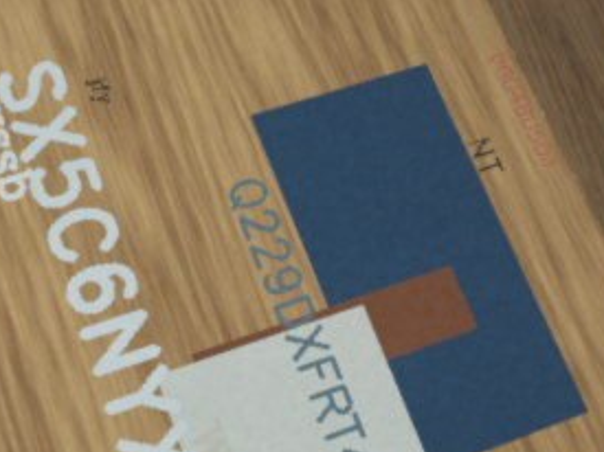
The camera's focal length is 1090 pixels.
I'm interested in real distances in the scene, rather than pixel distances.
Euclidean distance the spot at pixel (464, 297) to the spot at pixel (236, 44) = 128mm
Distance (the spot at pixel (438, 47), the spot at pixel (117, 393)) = 180mm
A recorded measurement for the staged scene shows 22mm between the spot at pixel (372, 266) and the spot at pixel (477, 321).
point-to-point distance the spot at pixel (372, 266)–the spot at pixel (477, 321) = 22mm
